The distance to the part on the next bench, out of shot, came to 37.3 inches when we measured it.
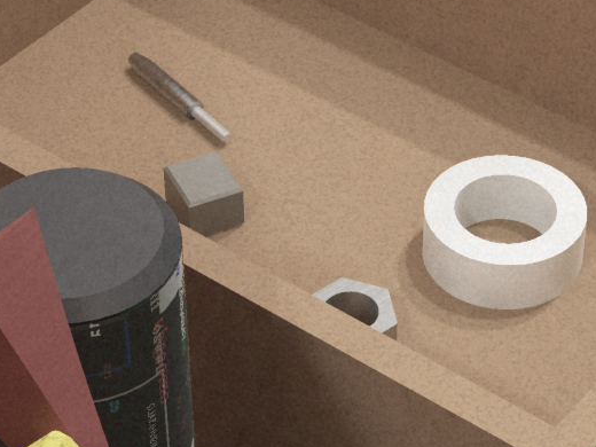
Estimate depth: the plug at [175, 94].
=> 29.7 inches.
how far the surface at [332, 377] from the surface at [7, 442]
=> 6.9 inches.
